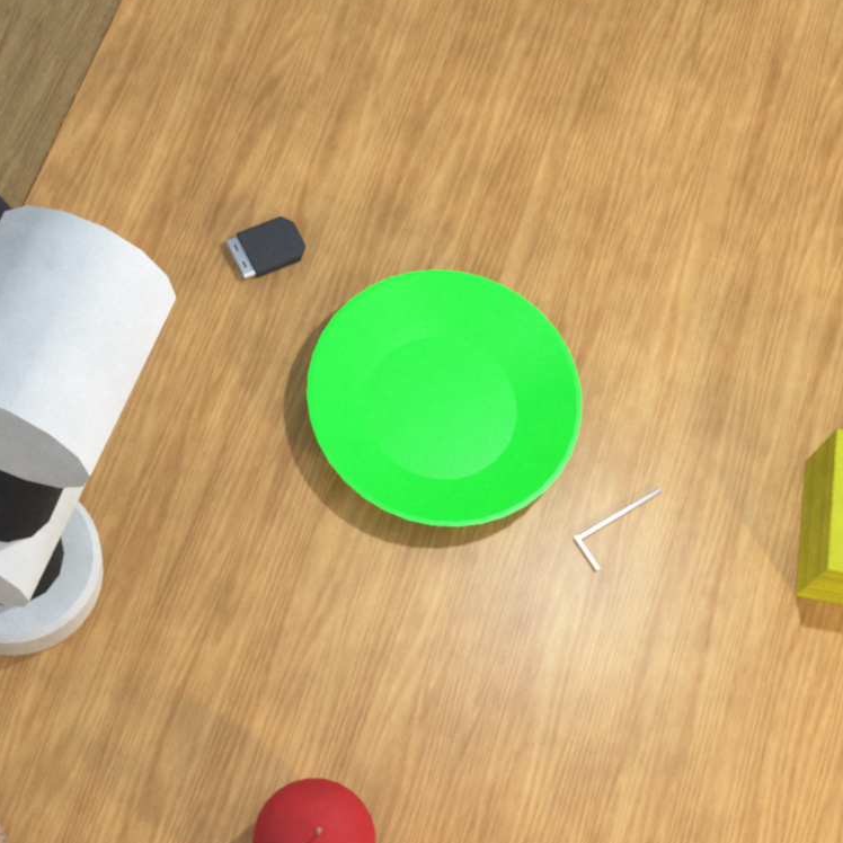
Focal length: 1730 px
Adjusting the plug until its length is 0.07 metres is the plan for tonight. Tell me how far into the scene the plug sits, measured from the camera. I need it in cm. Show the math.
True size ≈ 4.4 cm
Edge pixels: (234, 260), (299, 234)
Size in pixels = √((299 - 234)² + (260 - 234)²) = 70 px
Distance from the camera = focal length × true size / size in pixels = 1730 × 4.4 / 70 = 108.7 cm
